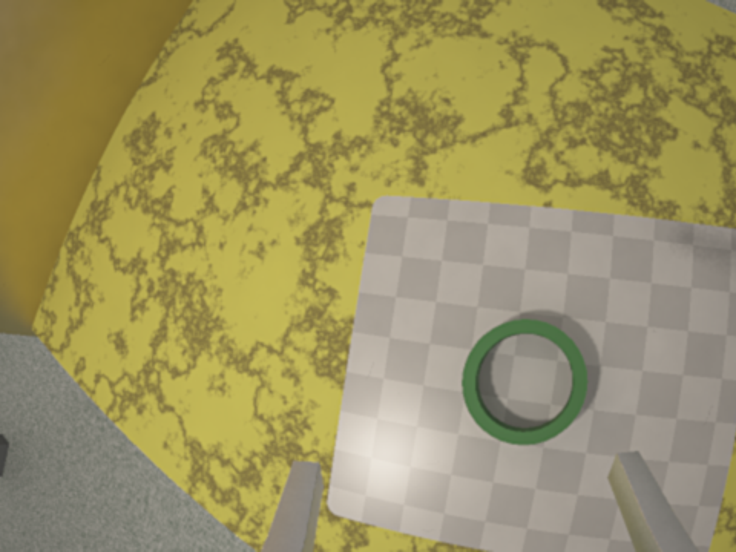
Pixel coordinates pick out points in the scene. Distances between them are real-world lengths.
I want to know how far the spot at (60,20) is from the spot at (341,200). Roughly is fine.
About 16 in
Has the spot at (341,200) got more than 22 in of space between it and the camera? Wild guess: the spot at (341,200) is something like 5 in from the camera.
No
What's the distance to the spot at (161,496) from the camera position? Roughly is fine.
About 62 in
